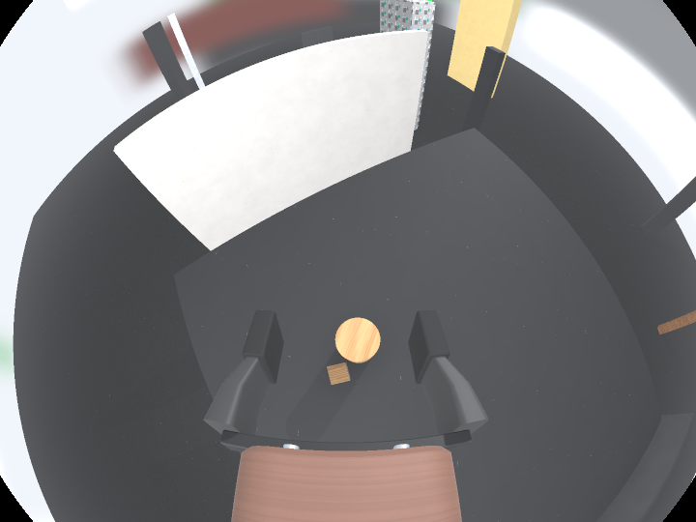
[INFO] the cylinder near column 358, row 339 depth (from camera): 274 millimeters
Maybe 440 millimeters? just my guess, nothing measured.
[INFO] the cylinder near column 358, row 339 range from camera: 274 millimeters
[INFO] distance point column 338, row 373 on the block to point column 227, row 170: 535 millimeters
